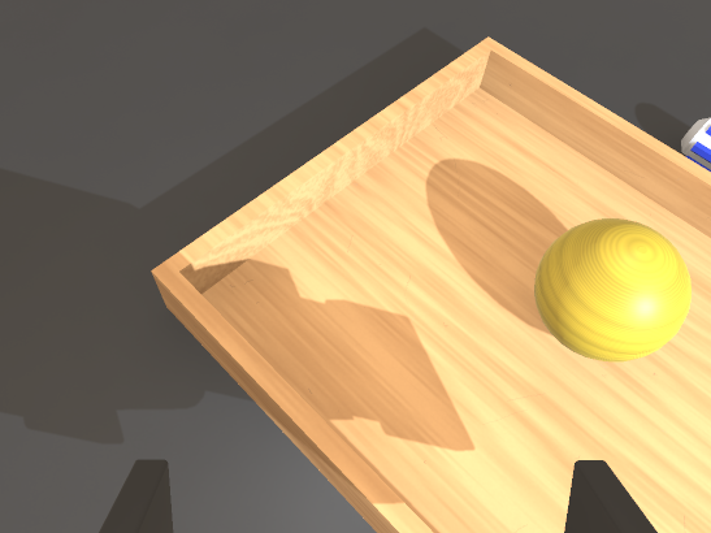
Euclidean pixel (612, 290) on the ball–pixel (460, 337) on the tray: 47 mm
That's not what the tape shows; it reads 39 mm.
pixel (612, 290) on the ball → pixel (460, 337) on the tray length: 39 mm
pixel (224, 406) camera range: 138 mm
